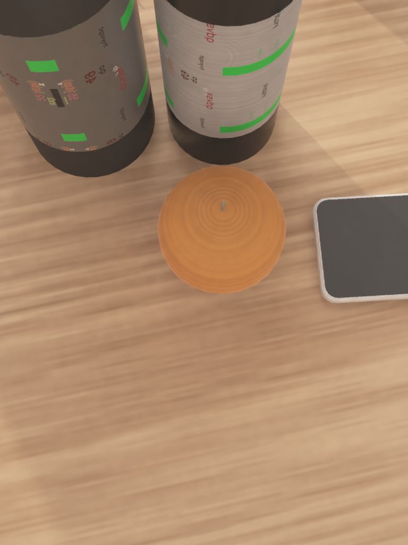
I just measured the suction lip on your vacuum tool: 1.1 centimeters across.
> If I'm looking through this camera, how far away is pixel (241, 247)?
34.4 centimeters
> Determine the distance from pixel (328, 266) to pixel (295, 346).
5.6 centimeters
